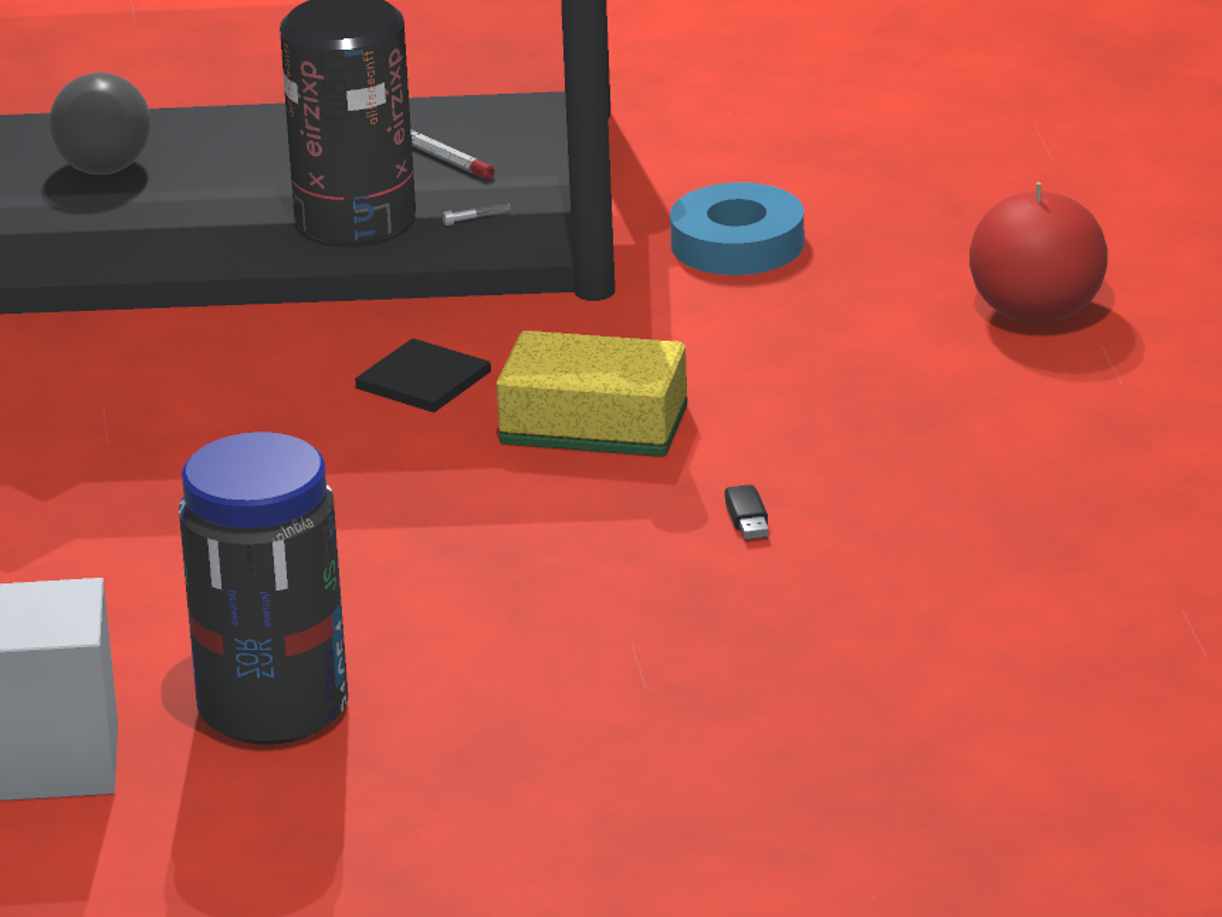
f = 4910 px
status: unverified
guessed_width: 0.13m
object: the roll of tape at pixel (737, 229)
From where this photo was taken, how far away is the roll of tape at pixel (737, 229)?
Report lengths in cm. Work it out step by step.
Physical size ≈ 7.1 cm
Edge pixels: (670, 228), (804, 228)
Size in pixels = 804 - 670 = 134 px
Depth = focal length * physical size / size in pixels = 4910 * 7.1 / 134 = 260.2 cm
